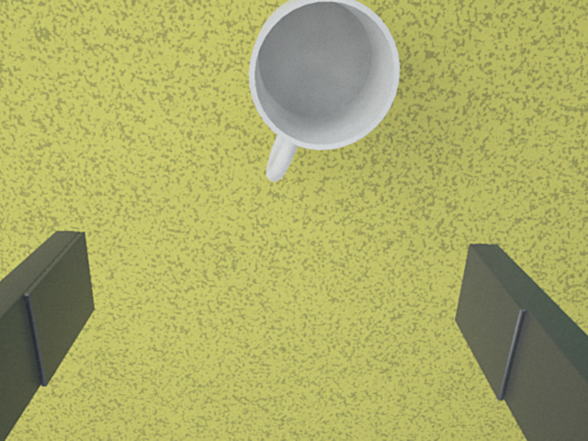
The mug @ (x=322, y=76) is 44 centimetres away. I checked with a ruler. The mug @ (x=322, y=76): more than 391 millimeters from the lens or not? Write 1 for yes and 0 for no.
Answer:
1
